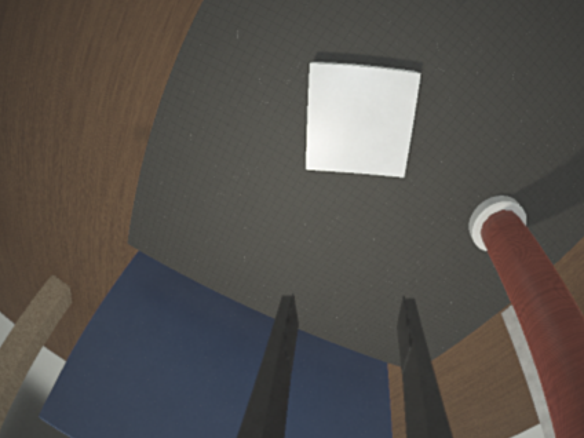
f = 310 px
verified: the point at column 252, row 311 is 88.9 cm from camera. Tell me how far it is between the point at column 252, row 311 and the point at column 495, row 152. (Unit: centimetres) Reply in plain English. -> The segment joining the point at column 252, row 311 and the point at column 495, row 152 has a length of 74.8 cm.
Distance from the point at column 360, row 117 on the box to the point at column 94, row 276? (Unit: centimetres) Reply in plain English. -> Measured in 3D, the distance from the point at column 360, row 117 on the box to the point at column 94, row 276 is 293.5 cm.
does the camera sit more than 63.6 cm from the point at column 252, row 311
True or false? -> True
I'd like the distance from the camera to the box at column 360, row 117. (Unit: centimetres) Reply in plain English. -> Seen from the camera, the box at column 360, row 117 lies at a depth of 41.7 cm.
